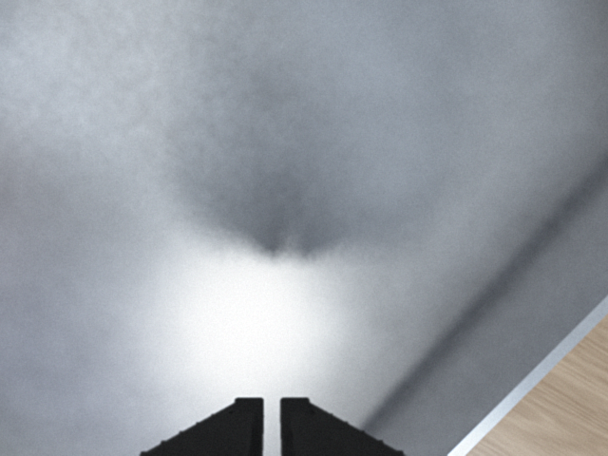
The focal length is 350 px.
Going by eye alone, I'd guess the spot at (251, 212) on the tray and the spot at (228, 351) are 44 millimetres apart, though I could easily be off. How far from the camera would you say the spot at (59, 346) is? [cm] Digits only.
13.7
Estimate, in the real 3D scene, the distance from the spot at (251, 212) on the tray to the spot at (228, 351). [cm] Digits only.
6
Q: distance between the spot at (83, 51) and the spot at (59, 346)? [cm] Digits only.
11.6
